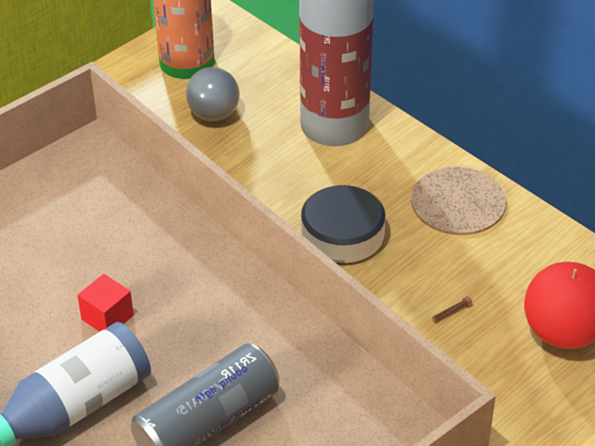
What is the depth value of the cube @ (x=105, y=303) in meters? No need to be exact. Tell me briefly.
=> 1.4 m.
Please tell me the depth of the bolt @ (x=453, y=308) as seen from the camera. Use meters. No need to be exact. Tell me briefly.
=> I'd say 1.4 m.
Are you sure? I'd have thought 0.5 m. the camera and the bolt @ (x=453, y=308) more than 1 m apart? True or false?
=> True.
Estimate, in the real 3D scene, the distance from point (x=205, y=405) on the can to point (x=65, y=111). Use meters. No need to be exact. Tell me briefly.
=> I'd say 0.4 m.
